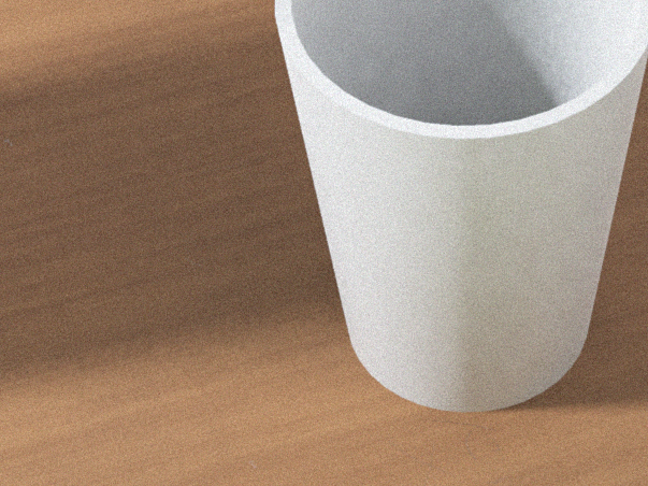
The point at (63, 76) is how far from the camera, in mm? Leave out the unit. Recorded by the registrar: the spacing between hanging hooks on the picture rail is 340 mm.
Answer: 751
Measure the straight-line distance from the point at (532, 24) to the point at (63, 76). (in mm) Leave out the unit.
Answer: 126
